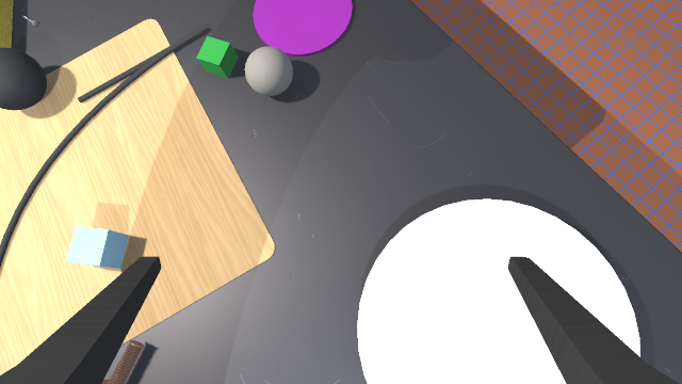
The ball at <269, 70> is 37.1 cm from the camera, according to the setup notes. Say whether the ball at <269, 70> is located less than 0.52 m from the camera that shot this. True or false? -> true
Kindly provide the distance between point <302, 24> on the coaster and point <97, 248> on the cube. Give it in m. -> 0.271
